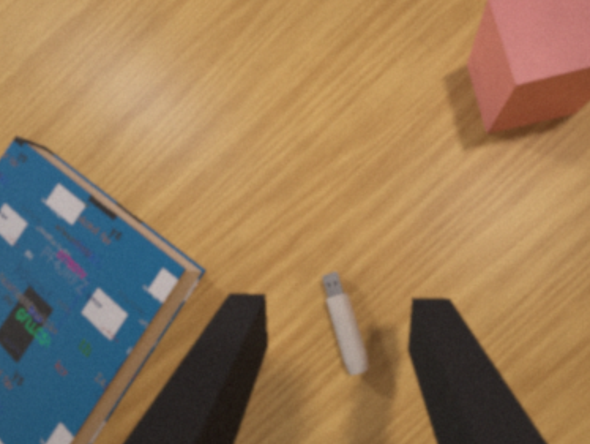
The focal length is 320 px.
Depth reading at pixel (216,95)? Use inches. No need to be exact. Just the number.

9

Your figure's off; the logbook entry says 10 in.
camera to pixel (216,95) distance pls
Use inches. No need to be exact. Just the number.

10

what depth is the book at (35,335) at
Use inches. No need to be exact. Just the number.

9

